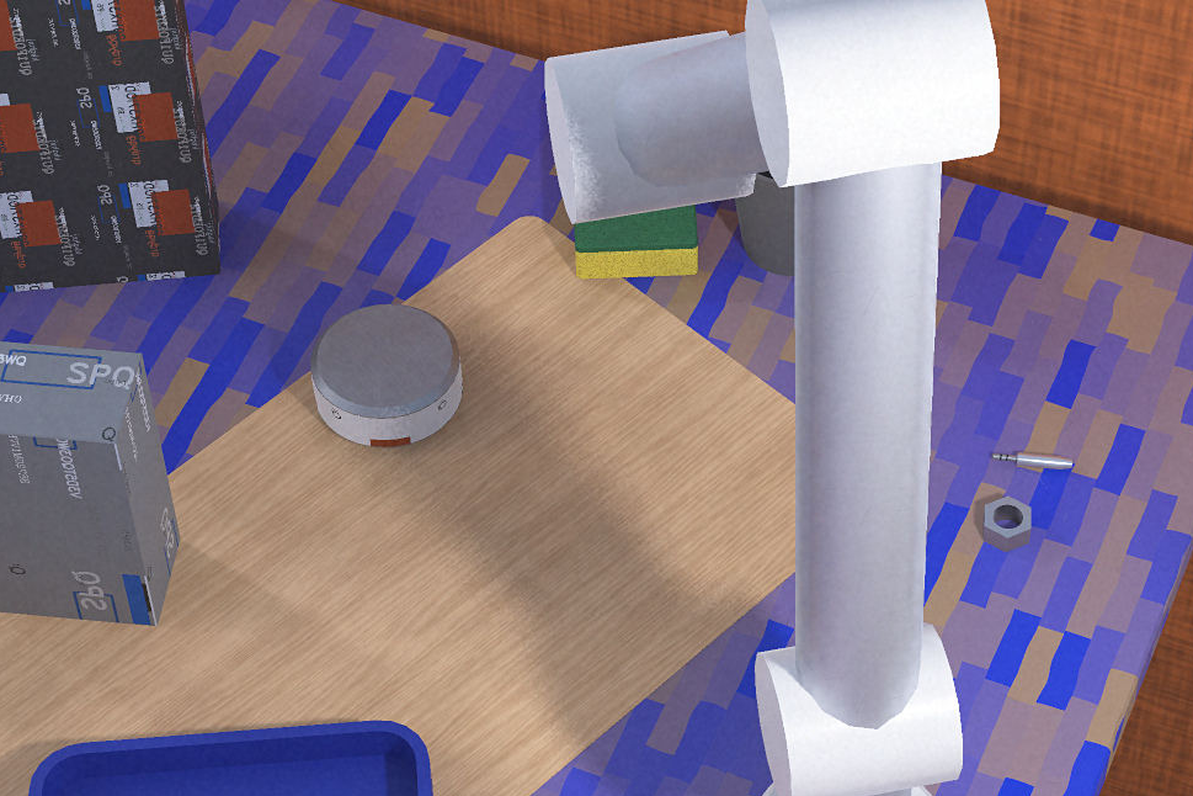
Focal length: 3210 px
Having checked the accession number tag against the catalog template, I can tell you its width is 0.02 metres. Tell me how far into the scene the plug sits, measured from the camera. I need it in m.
1.81 metres
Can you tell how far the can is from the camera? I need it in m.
1.81 metres
